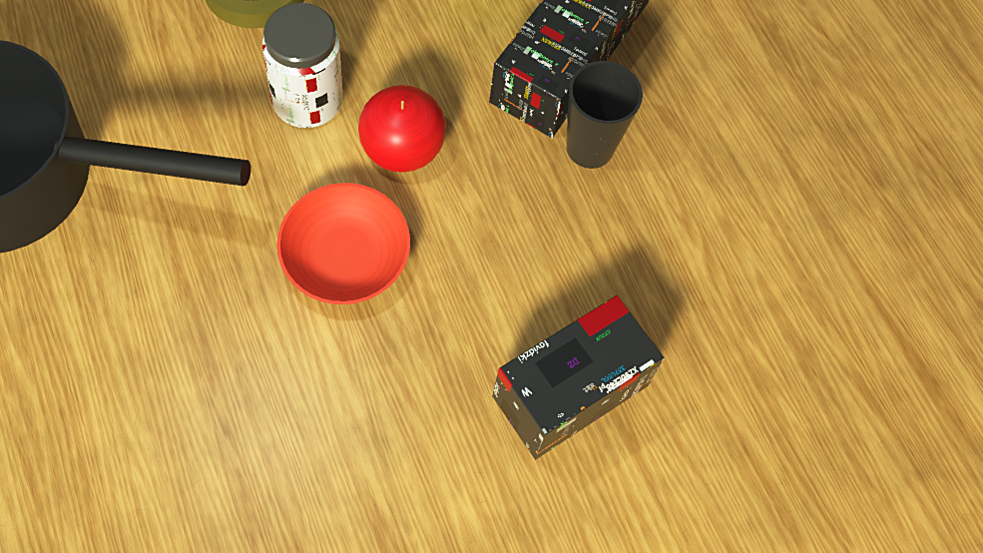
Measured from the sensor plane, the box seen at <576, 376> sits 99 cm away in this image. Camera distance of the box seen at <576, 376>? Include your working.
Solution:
Depth = 99.0 cm (given)
Answer: 99.0 cm
